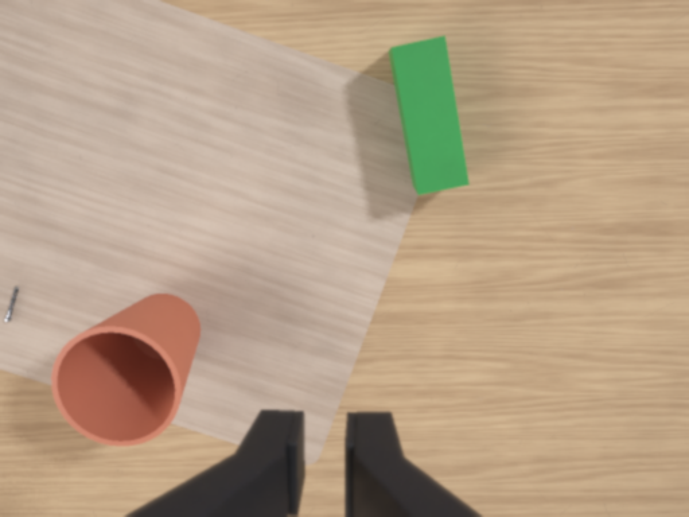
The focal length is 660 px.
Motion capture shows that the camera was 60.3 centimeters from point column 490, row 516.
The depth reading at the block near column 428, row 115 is 46.8 centimeters.
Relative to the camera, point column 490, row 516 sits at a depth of 60.3 centimeters.
